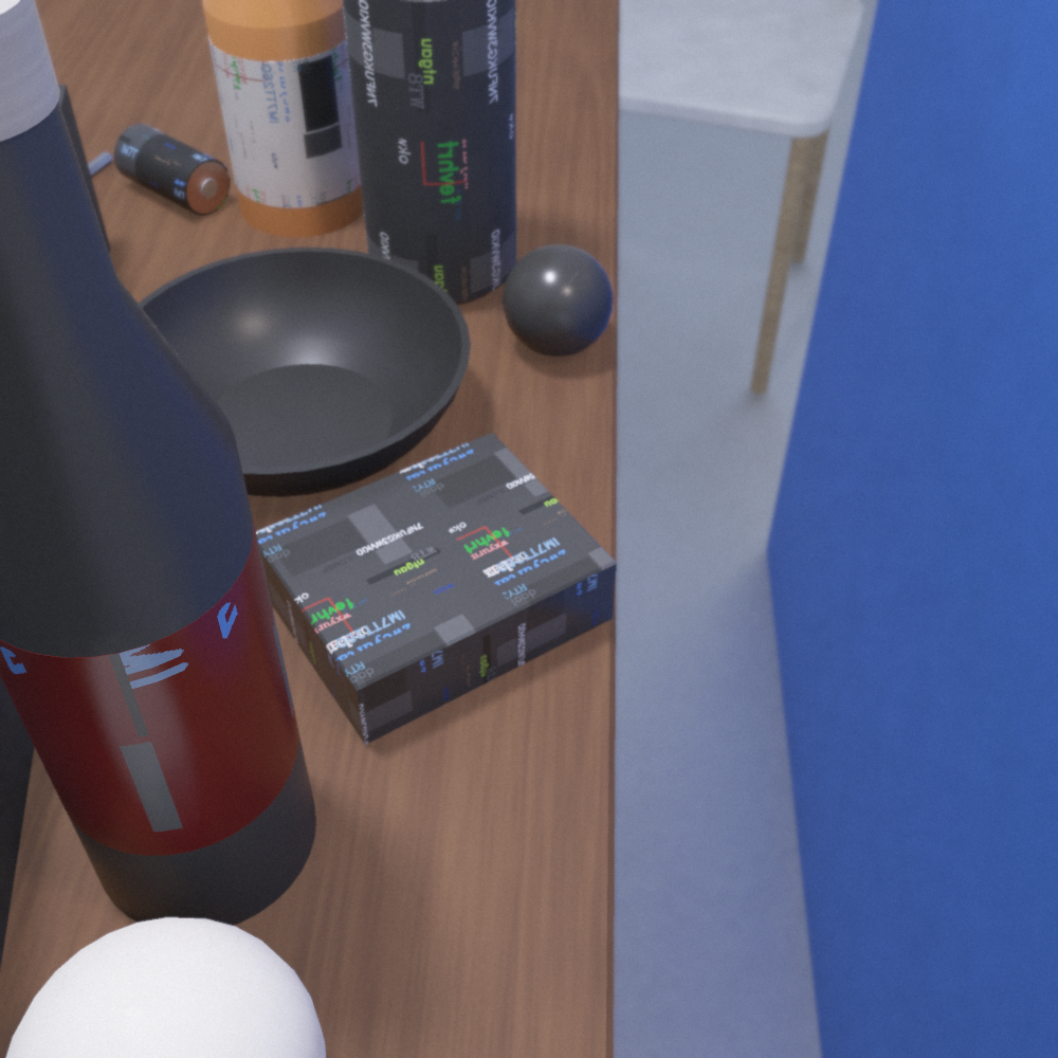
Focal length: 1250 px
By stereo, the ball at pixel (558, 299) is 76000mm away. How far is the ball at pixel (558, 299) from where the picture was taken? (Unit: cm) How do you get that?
76000mm can't be right, so I'll go by the picture.
True size ≈ 4.1 cm
Edge pixels: (503, 300), (612, 300)
Size in the image = 612 − 503 = 109 px
Depth = focal length × true size ÷ size in the image = 1250 × 4.1 ÷ 109 = 47.0 cm
